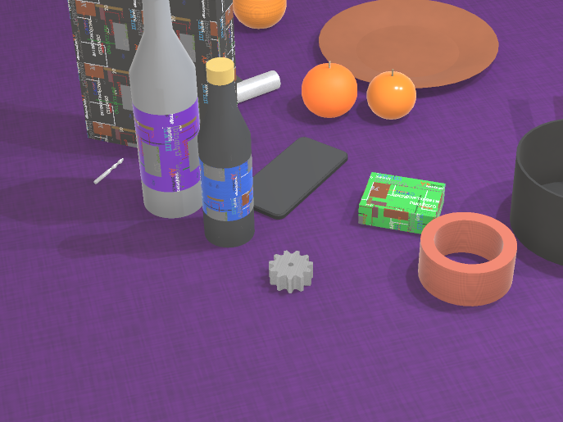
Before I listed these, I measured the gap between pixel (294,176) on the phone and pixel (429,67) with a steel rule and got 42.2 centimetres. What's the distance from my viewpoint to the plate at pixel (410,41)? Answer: around 215 centimetres
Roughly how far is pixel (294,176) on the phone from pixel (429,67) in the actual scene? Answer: 42.2 centimetres
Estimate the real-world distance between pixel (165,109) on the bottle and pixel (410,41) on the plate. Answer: around 69.5 centimetres
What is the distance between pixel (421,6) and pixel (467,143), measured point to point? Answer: around 44.7 centimetres
